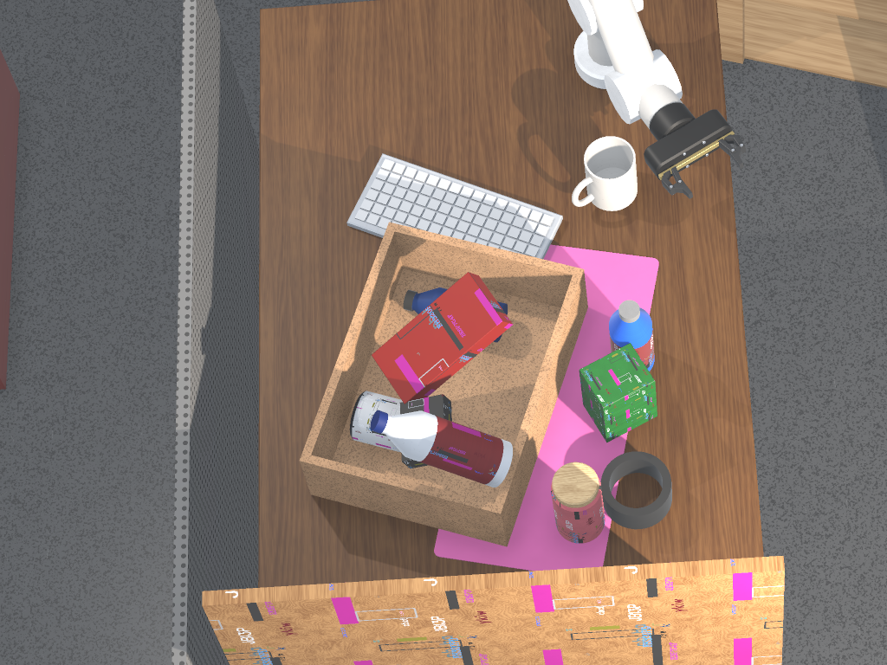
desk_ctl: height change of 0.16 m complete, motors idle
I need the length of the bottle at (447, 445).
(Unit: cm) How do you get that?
Depth ~ 394.2 cm
Edges: (371, 419), (509, 467)
Size in pixels = sqrt((509 - 371)**2 + (467 - 419)**2) = 146 px
Focal length ~ 2840 px
True size = depth * size in pixels / focal length = 394.2 * 146 / 2840 = 20.3 cm
